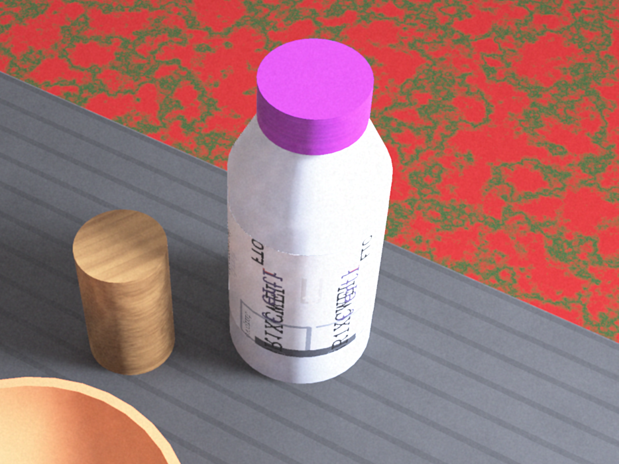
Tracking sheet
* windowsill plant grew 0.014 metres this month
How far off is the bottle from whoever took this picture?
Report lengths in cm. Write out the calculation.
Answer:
Physical span ≈ 4.4 cm
Edges: (227, 211), (386, 211)
Apparent span = 386 - 227 = 159 px
Focal length ≈ 1210 px
Distance = focal length * physical span / apparent span = 1210 * 4.4 / 159 = 33.5 cm
